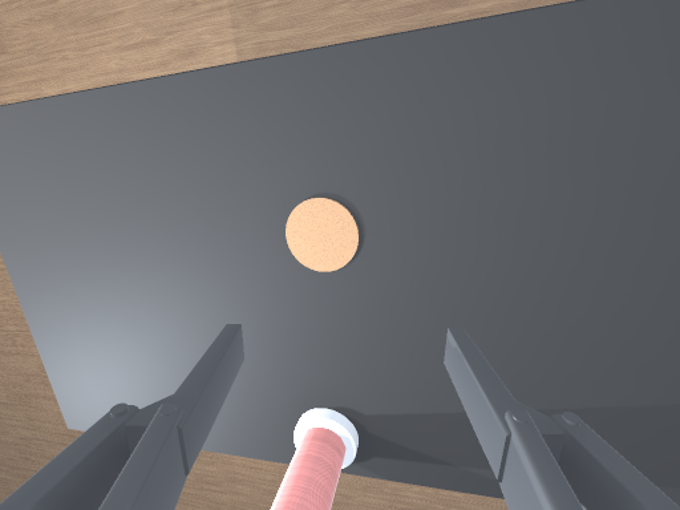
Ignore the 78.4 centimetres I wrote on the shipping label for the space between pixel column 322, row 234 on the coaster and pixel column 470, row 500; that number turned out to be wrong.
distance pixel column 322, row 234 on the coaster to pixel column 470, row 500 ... 167.5 centimetres
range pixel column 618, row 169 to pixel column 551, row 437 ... 30.8 centimetres
